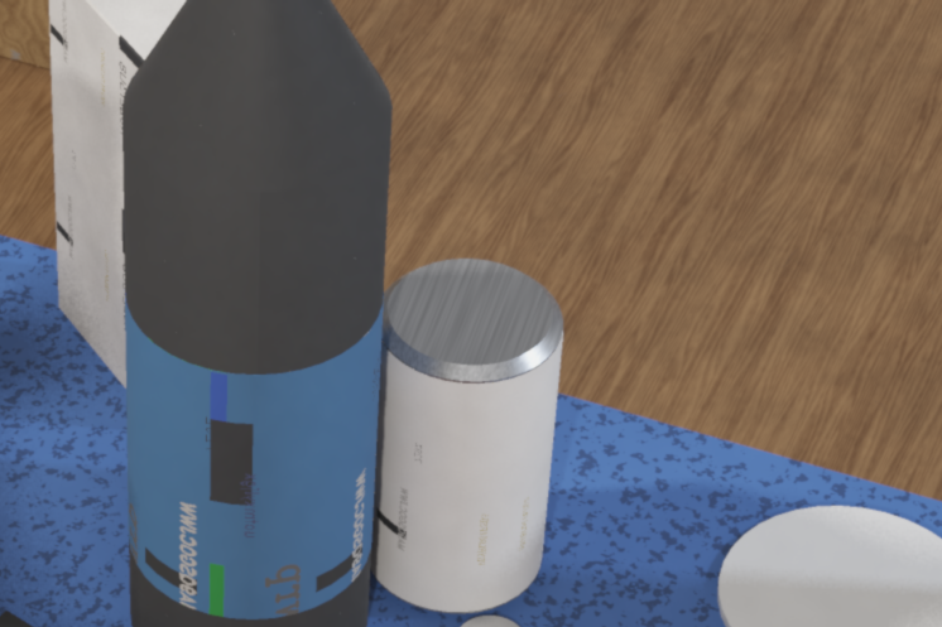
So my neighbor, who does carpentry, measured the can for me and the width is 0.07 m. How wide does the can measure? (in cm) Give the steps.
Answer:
True span: about 7.0 cm (from the question)
There's nothing to calculate: the width is 7.0 cm.
